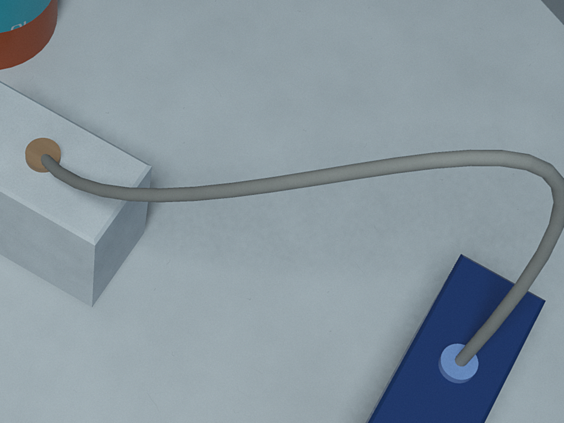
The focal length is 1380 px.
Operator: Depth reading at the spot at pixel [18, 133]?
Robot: 75.3 cm.
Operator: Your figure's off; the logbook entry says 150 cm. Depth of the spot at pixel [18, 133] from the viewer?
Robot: 150 cm.
